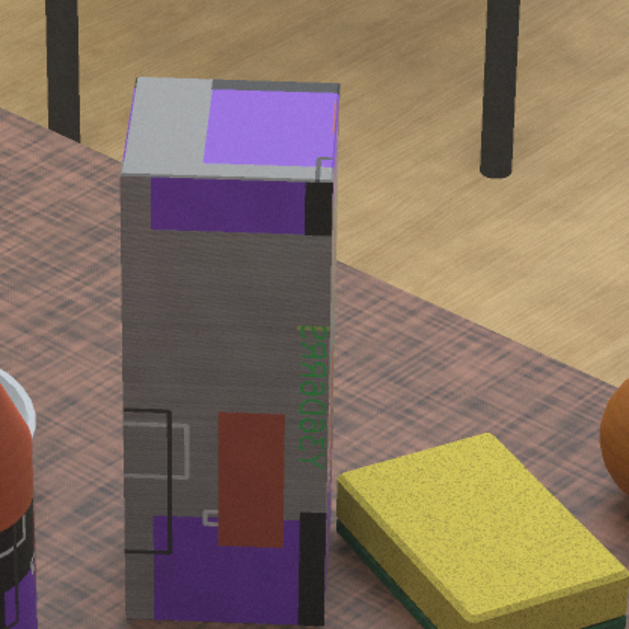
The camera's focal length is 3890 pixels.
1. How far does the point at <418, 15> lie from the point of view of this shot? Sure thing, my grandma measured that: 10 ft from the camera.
Relative to the camera, the point at <418, 15> sits at a depth of 10 ft.
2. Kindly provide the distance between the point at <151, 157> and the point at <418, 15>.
Between the point at <151, 157> and the point at <418, 15>, the distance is 6.3 ft.
